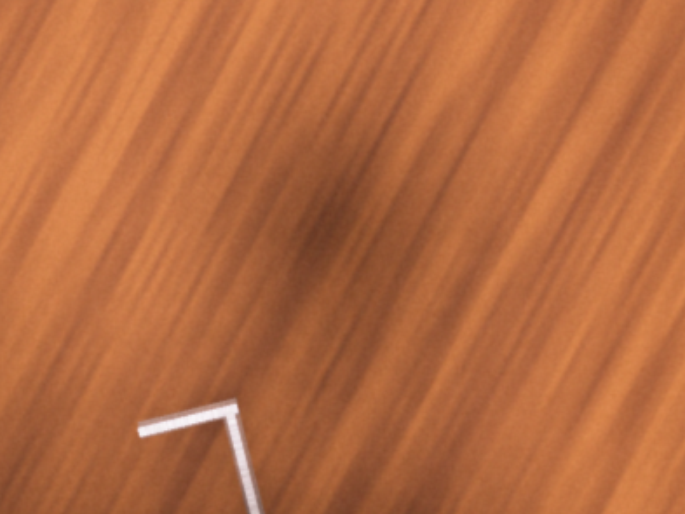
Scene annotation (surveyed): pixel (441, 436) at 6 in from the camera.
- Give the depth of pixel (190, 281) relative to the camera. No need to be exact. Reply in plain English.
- The z-distance from the camera to pixel (190, 281) is 6 in.
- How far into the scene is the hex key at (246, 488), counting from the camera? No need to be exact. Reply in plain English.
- The camera is separated from the hex key at (246, 488) by 6 in.
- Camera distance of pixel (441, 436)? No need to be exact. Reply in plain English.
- Pixel (441, 436) sits 6 in from the camera.
